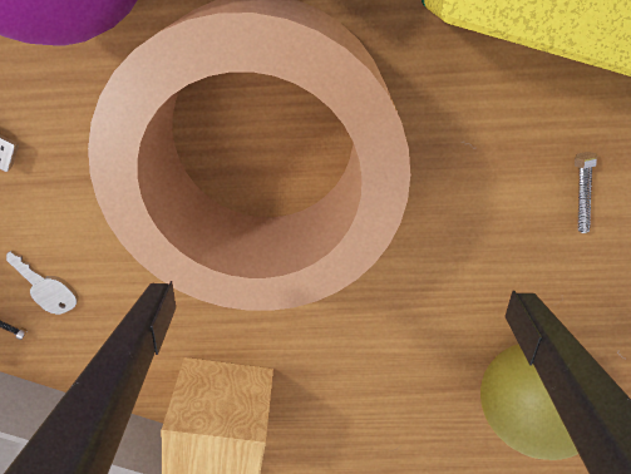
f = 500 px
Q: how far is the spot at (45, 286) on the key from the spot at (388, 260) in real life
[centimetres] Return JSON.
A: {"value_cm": 17.3}
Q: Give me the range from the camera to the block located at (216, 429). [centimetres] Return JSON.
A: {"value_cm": 23.9}
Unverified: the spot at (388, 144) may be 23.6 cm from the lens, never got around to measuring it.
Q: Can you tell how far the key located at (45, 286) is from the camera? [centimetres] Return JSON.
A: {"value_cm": 24.7}
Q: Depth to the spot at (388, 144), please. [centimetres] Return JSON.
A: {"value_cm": 16}
